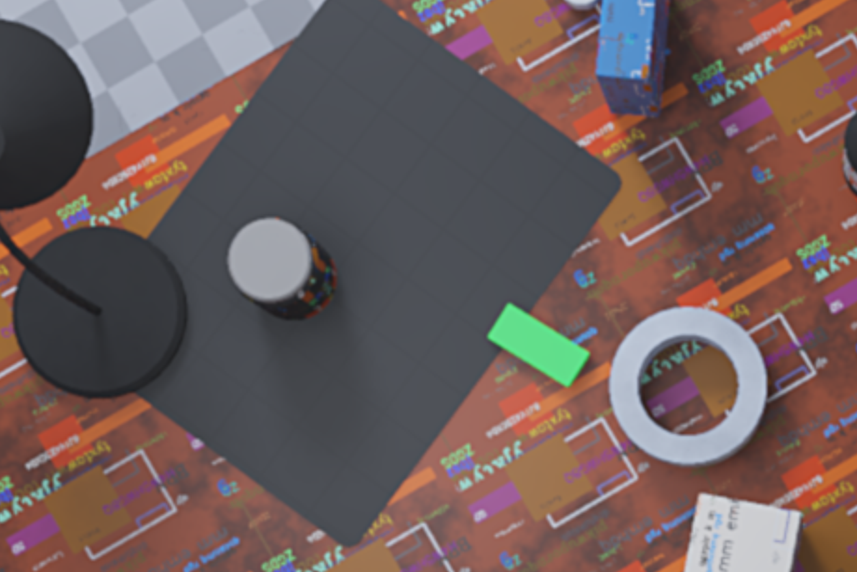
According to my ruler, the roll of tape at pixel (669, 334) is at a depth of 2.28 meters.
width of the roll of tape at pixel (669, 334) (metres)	0.1
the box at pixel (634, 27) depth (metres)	2.19
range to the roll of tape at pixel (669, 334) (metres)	2.28
